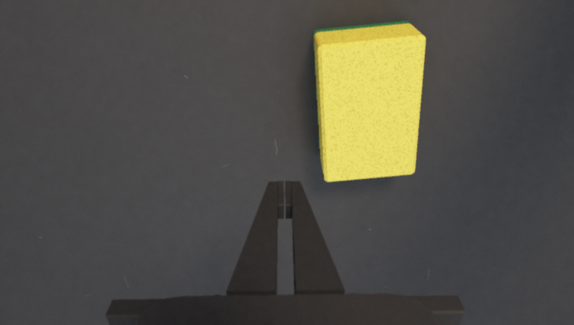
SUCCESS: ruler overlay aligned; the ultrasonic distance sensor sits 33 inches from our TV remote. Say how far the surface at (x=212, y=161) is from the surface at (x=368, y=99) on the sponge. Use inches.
I'd say 5 inches.
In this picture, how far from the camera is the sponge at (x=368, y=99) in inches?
Roughly 10 inches from the viewpoint.
